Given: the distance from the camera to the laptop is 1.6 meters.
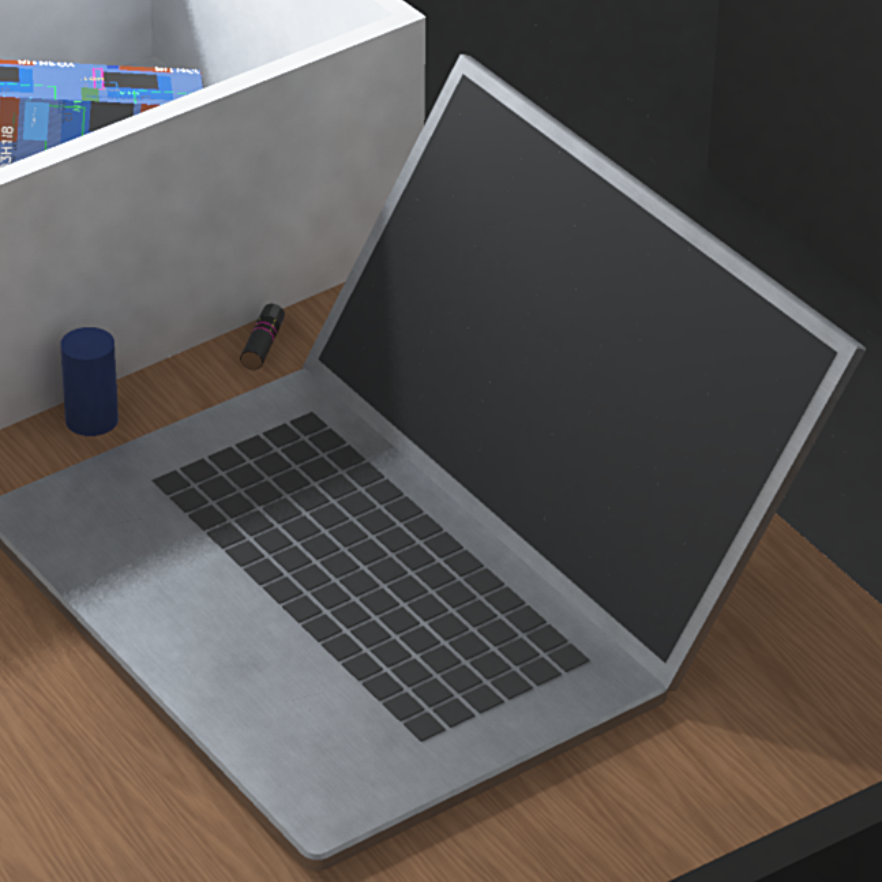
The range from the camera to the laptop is 1.6 meters.
